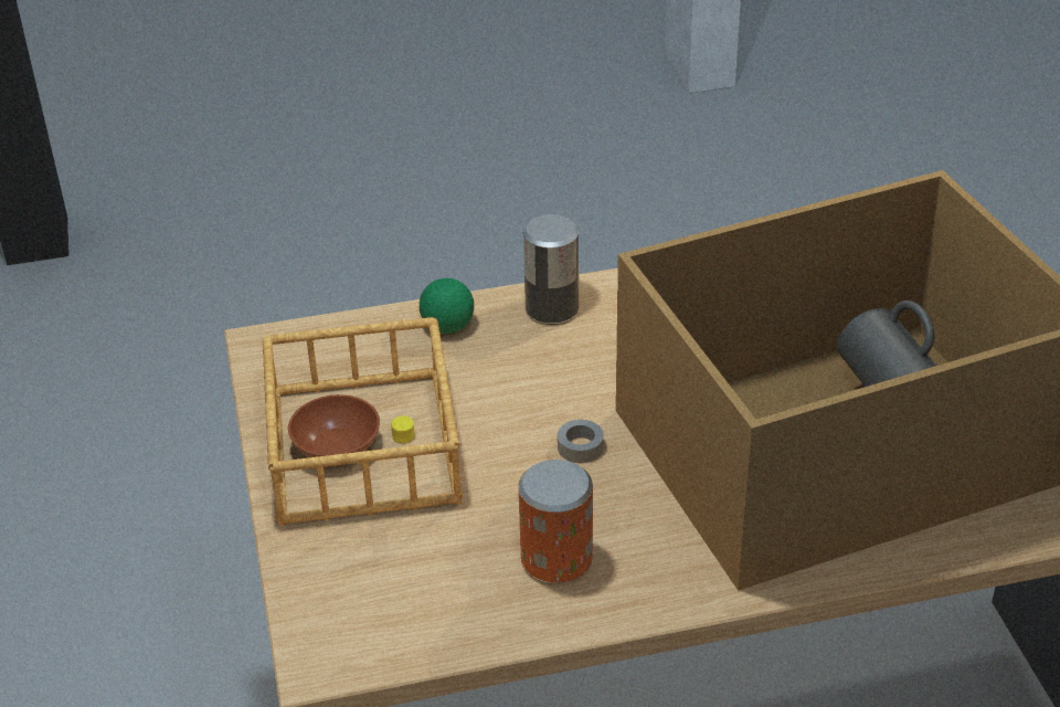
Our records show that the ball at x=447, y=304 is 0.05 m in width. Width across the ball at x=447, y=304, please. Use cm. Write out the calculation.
Real span = 5.0 cm (given)
There's nothing to calculate: the width is 5.0 cm.
